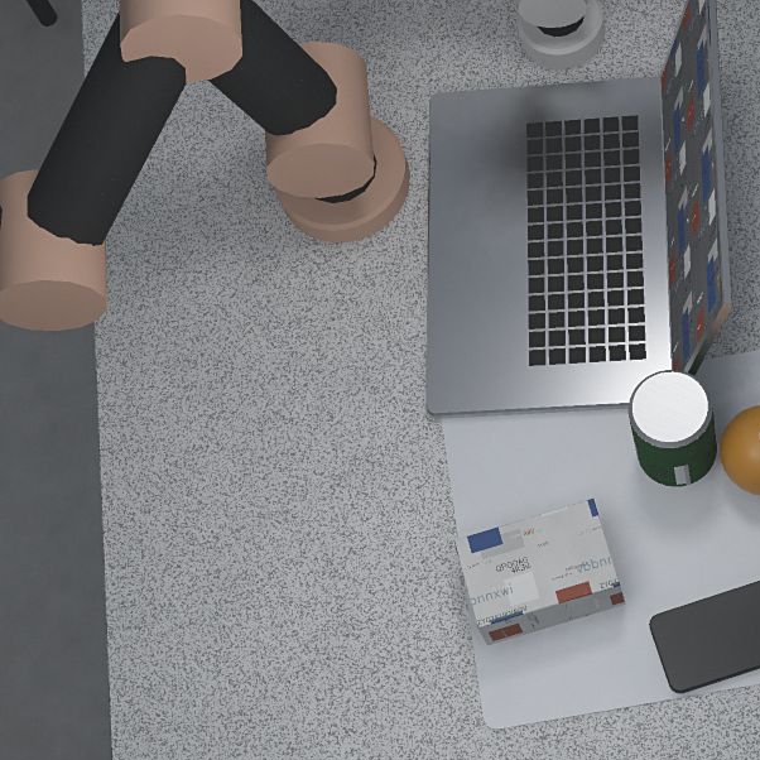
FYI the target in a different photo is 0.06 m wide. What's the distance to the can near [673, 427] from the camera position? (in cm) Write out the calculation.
Physical span ≈ 7.0 cm
Edge pixels: (633, 432), (713, 423)
Apparent span = √((713 - 633)² + (432 - 423)²) = 81 px
Focal length ≈ 1970 px
Distance from the camera = focal length × physical span / apparent span = 1970 × 7.0 / 81 = 170.2 cm
